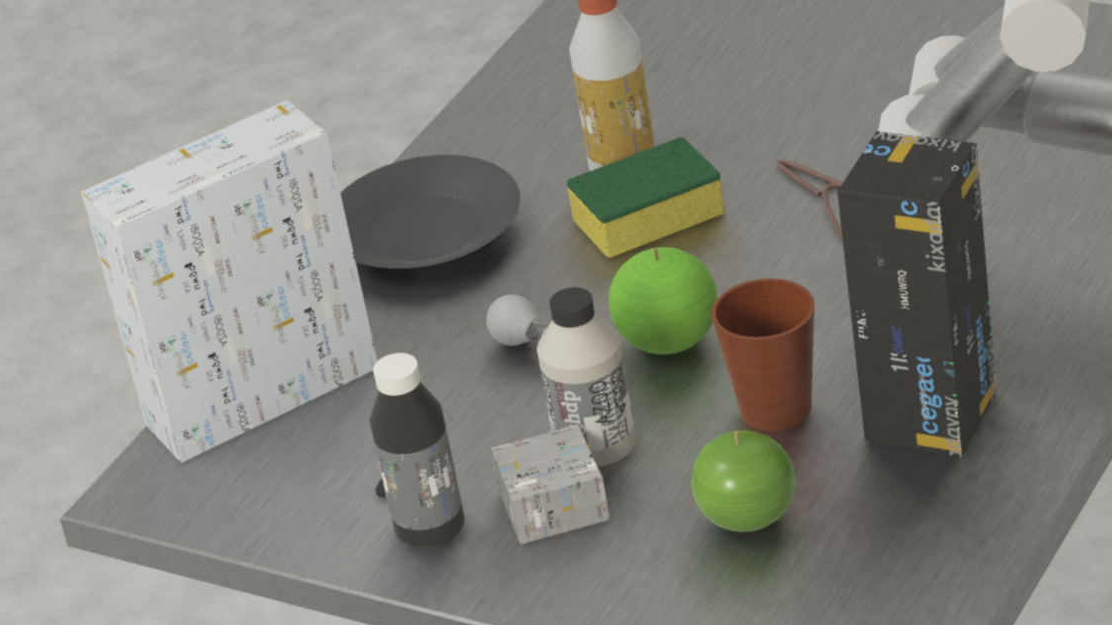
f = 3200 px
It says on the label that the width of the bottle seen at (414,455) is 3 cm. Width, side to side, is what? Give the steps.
True span = 3.0 cm (your figure)
So the width is 3.0 cm.
